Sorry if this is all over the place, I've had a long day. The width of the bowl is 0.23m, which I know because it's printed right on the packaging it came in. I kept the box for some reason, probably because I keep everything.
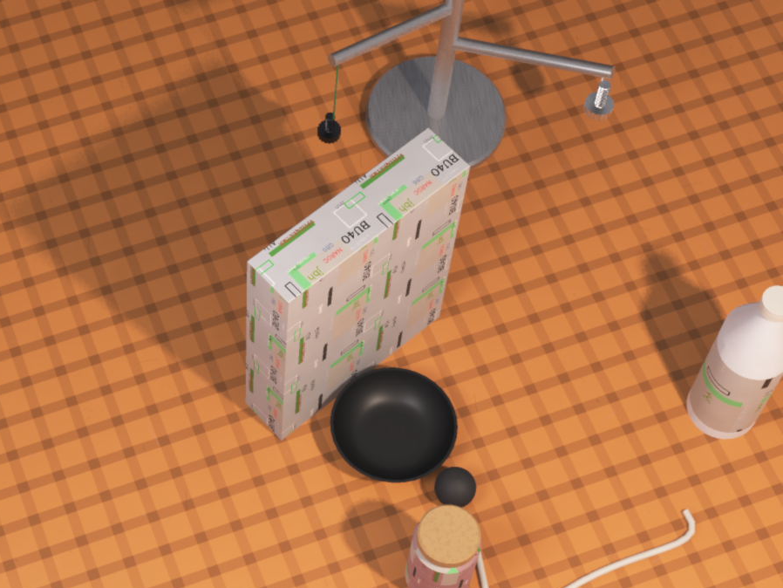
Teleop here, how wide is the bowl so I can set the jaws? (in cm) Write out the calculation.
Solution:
Actual size ≈ 23.0 cm (given)
No estimate is needed, so the answer is 23.0 cm.
